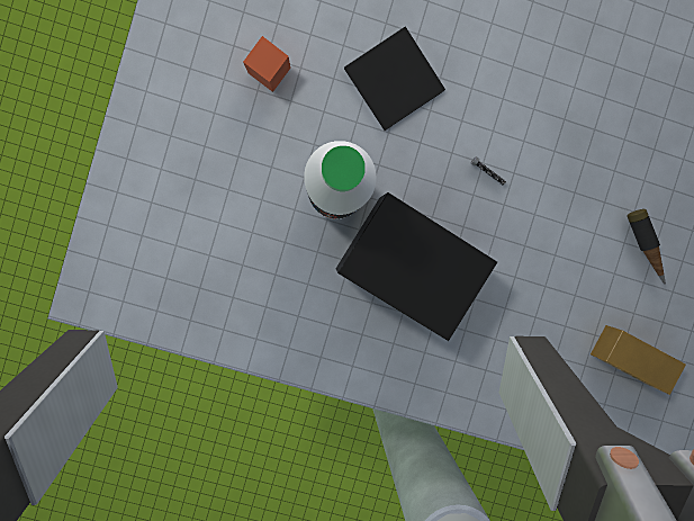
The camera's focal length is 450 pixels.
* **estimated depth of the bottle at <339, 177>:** 12.1 inches
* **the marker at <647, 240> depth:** 18.9 inches
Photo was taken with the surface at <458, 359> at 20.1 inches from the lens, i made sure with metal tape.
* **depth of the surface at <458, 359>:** 20.1 inches
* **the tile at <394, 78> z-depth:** 19.1 inches
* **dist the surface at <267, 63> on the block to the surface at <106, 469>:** 57.8 inches
